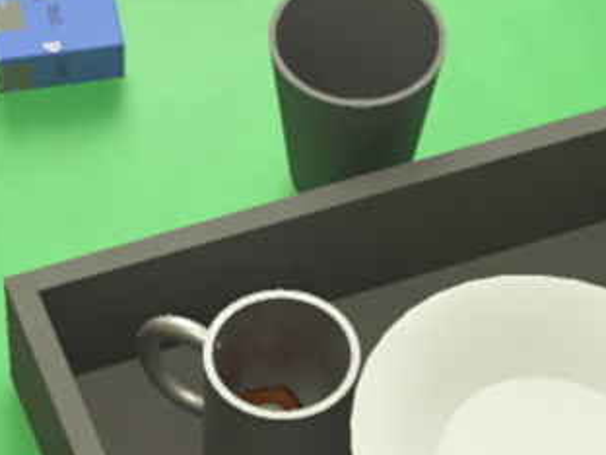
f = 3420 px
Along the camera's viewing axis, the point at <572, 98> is 1.64 m out.
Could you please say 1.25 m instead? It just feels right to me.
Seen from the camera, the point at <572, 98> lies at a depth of 1.64 m.
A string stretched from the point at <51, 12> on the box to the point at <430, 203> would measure 0.22 m.
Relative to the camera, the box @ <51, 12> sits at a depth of 1.63 m.
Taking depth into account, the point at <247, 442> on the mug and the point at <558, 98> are 0.29 m apart.
